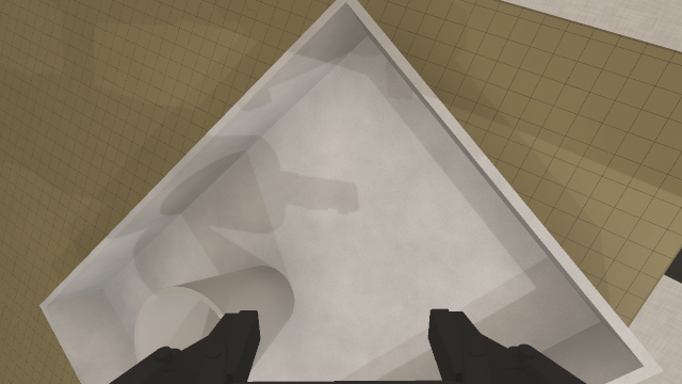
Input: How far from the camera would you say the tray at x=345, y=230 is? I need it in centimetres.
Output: around 22.7 cm
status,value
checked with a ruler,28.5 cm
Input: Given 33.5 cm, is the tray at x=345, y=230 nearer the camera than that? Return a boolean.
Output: true
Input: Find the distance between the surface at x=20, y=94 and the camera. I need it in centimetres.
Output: around 41.2 cm
